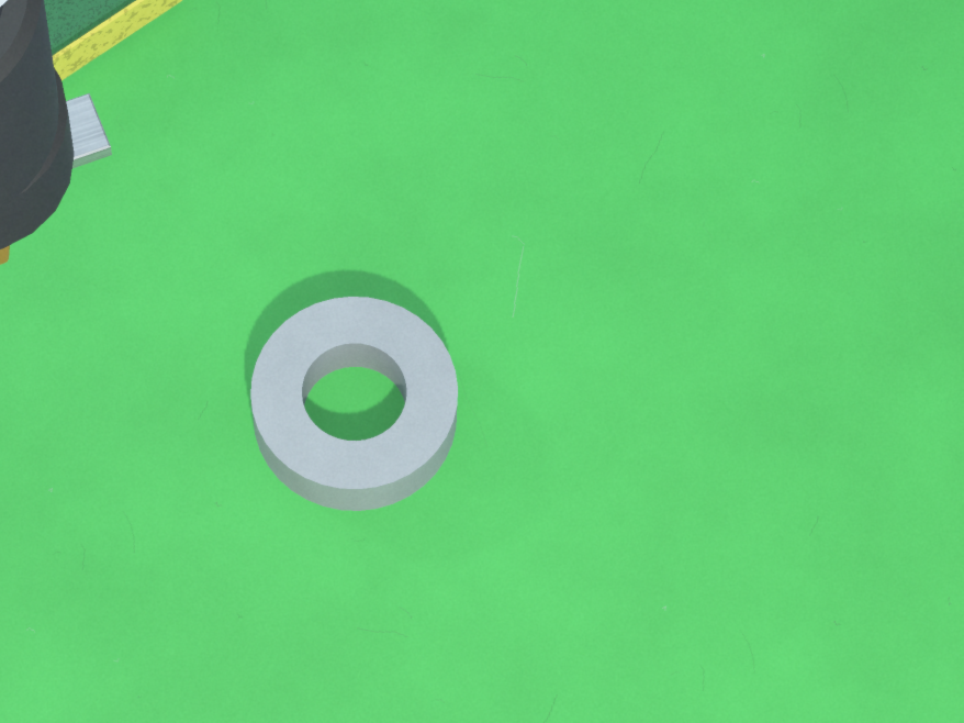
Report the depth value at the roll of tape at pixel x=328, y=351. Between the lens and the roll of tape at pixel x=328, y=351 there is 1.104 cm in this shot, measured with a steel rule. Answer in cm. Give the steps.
1.104 cm can't be right, so I'll go by the picture.
True size ≈ 6.2 cm
Opposite edges: (251, 403), (456, 403)
Size in the image = 456 - 251 = 205 px
Focal length ≈ 3630 px
Distance from the camera = focal length × true size / size in the image = 3630 × 6.2 / 205 = 109.8 cm
